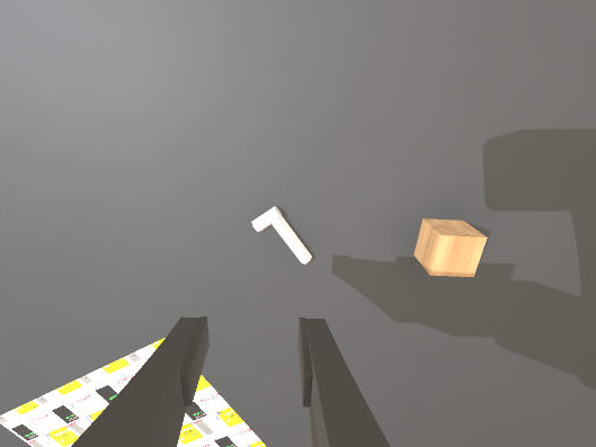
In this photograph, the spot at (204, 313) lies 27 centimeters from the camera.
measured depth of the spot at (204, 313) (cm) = 27
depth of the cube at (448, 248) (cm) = 22
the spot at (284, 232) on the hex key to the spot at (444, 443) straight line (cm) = 31
